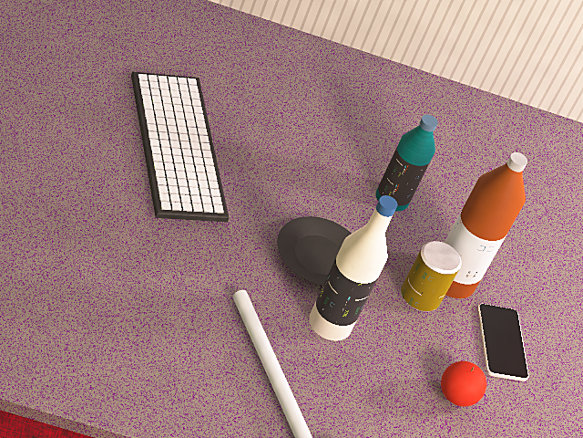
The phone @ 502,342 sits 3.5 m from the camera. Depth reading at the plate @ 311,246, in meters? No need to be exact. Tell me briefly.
Depth: 3.5 m.
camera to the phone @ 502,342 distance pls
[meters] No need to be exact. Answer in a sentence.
It's 3.5 m away.
